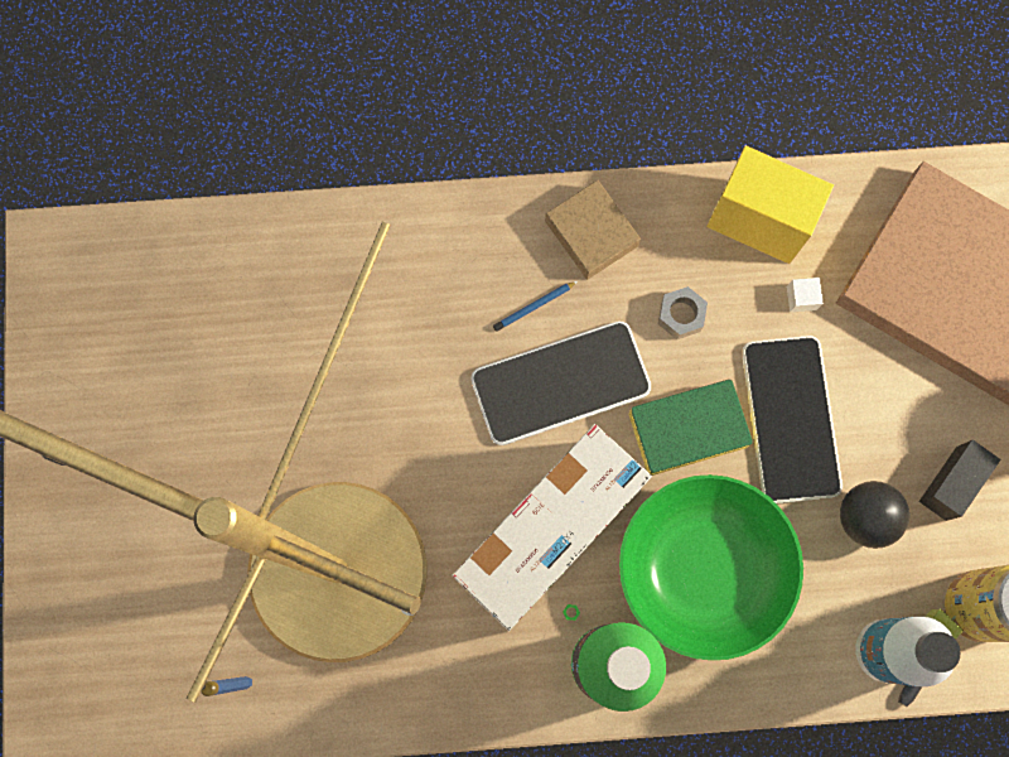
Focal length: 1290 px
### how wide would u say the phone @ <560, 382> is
roughly 2.8 inches

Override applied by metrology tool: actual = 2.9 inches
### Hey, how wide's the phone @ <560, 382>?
2.9 inches

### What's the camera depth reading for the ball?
roughly 43.2 inches

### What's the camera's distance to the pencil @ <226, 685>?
roughly 32.3 inches

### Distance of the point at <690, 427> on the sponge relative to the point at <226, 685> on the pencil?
roughly 19.4 inches

